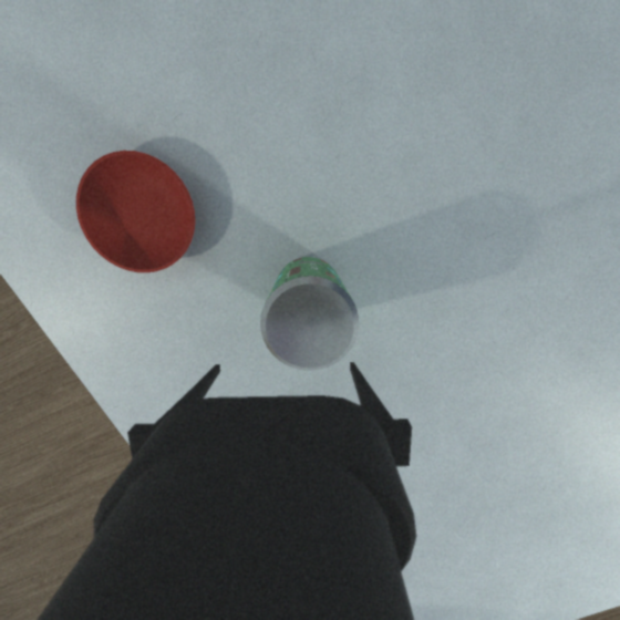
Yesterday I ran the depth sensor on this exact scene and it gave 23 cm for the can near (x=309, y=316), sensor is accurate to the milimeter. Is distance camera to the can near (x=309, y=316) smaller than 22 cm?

no

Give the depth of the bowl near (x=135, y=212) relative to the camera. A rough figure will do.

33 cm

